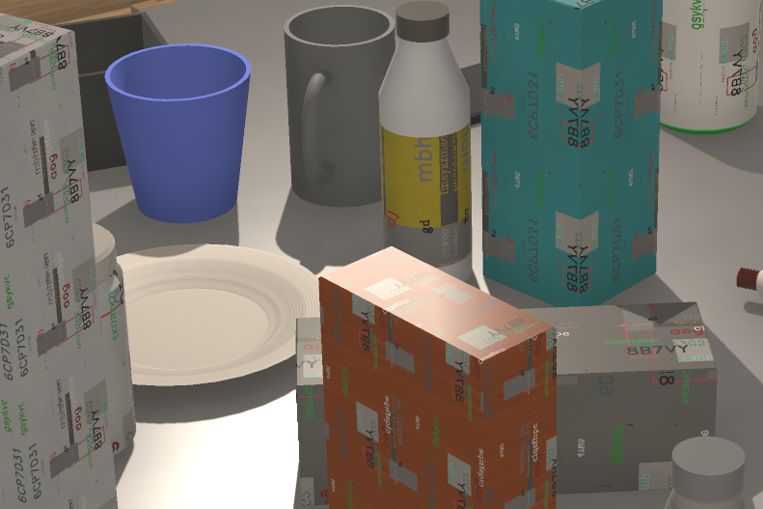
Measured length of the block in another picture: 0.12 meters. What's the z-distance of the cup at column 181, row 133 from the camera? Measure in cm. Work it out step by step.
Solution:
Real size ~ 11.5 cm
Endpoints: (177, 44), (177, 222)
Size in the image = 222 - 44 = 178 px
Focal length ~ 2410 px
Depth = focal length * real size / size in the image = 2410 * 11.5 / 178 = 155.7 cm
